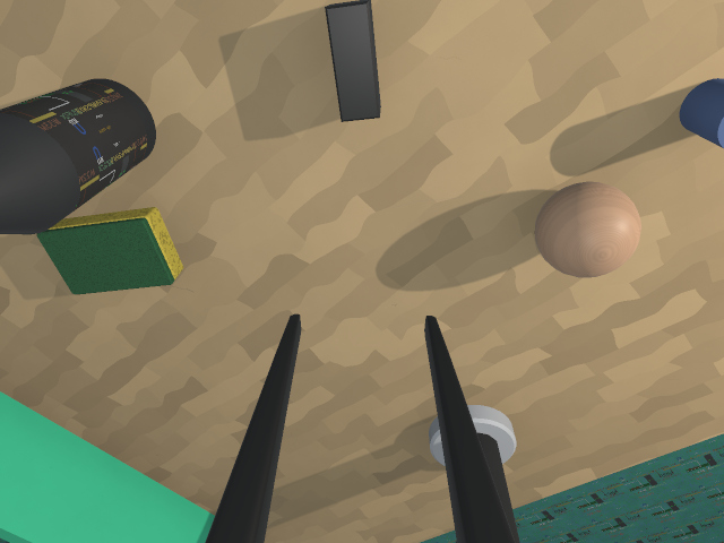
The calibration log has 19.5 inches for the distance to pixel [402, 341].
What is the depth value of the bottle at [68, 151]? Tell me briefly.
The camera depth at the bottle at [68, 151] is 11.1 inches.
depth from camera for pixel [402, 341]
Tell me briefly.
Pixel [402, 341] sits 19.5 inches from the camera.
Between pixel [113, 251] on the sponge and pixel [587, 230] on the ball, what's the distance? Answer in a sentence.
Taking depth into account, pixel [113, 251] on the sponge and pixel [587, 230] on the ball are 15.9 inches apart.
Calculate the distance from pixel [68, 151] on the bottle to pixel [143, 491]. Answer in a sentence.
A string stretched from pixel [68, 151] on the bottle to pixel [143, 491] would measure 21.9 inches.
